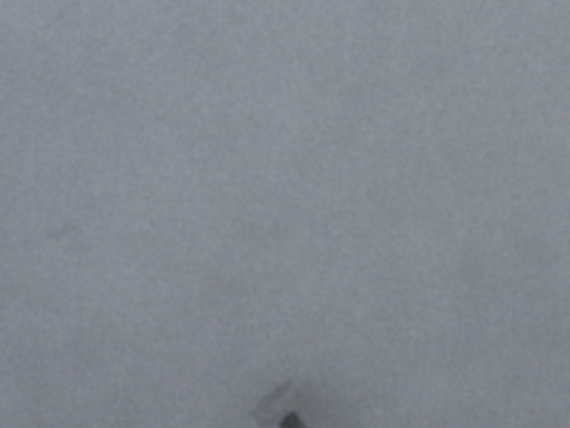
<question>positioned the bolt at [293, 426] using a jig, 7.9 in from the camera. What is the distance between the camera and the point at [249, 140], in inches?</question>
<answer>7.8 in</answer>
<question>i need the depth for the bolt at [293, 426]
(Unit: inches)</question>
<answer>7.9 in</answer>
